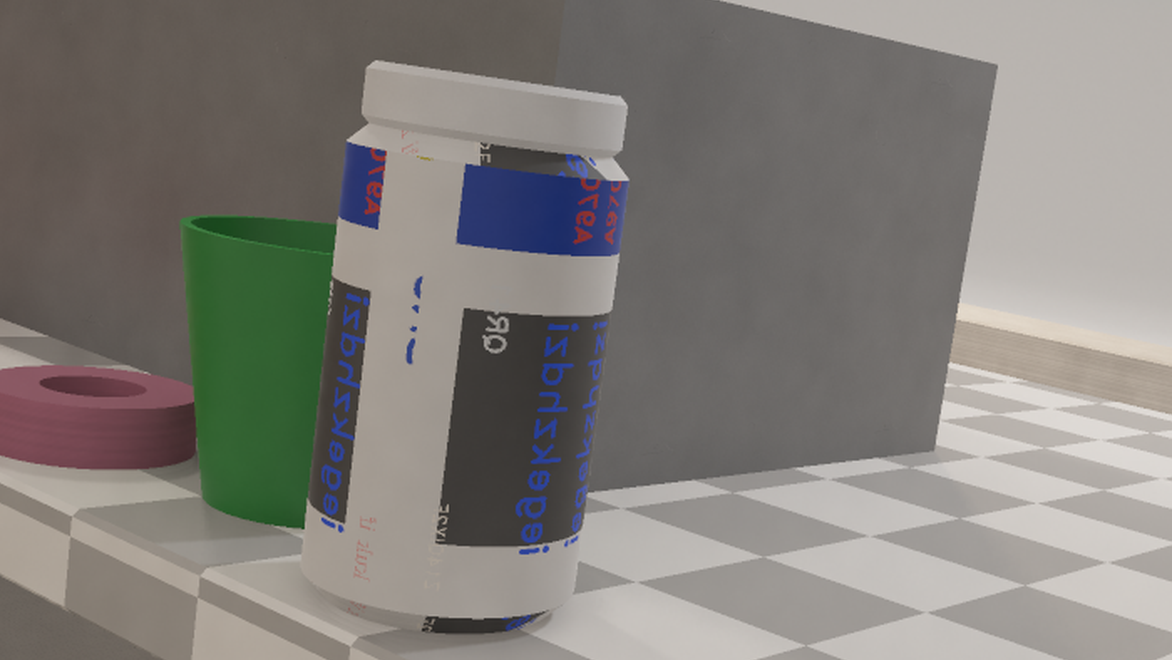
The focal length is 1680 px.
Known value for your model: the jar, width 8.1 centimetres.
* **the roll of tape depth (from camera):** 61.1 centimetres
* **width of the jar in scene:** 8.1 centimetres
